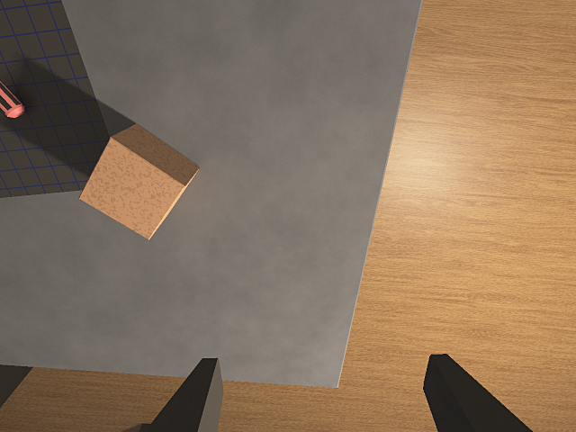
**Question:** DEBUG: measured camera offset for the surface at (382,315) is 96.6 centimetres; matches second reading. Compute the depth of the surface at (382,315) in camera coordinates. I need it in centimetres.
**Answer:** 96.6 cm from the camera.

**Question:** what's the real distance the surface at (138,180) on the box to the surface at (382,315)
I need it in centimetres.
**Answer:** Straight line: 89.5 cm.

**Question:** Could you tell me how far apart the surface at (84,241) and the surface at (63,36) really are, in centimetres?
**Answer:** 15.1 cm

